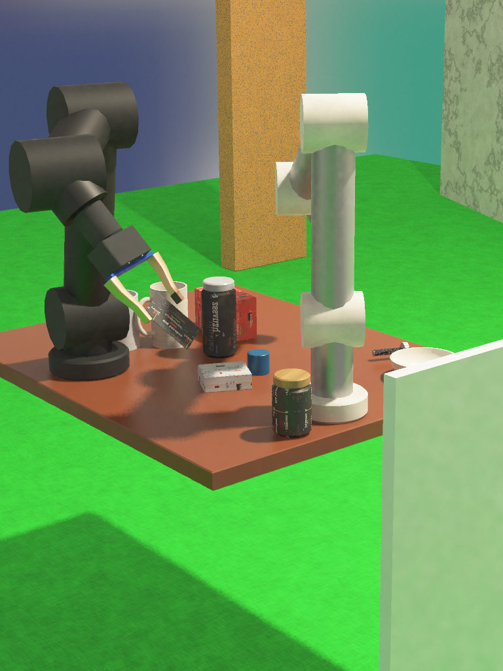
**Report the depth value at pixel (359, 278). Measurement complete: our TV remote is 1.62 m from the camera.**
The scene depth at pixel (359, 278) is 5.31 m.

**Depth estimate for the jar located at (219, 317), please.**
The jar located at (219, 317) has a depth from the camera of 2.29 m.

